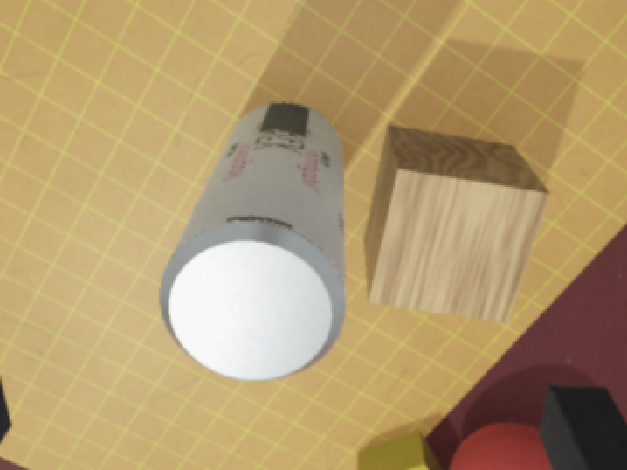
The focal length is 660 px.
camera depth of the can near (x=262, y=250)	0.176 m.
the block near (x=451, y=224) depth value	0.254 m.
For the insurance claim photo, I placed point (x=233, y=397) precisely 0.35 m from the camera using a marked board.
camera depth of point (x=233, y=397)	0.35 m.
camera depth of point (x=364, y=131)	0.285 m.
